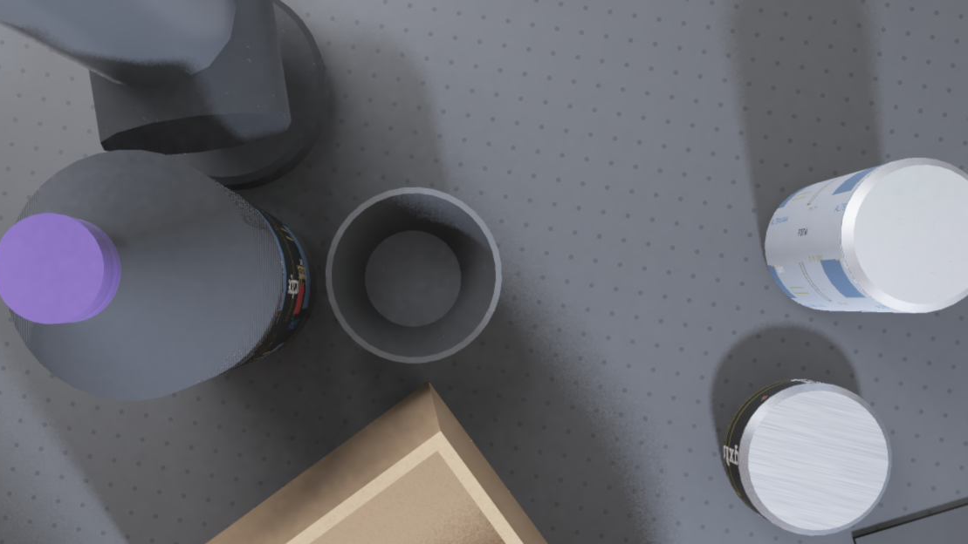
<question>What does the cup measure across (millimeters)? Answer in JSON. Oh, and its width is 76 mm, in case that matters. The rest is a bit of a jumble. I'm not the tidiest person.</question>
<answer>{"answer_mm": 76}</answer>
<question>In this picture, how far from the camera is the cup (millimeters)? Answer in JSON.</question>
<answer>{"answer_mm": 497}</answer>
